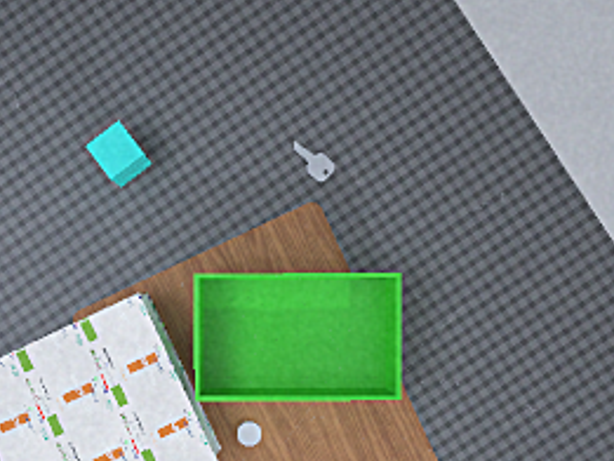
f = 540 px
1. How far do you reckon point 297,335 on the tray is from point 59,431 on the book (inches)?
~7.5 inches
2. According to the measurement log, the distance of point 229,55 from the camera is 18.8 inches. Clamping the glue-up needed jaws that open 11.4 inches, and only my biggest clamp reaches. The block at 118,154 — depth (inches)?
~16.8 inches
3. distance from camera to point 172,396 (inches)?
~15.8 inches
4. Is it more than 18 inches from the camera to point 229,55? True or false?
true
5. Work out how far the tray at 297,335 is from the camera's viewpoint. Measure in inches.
~17.8 inches
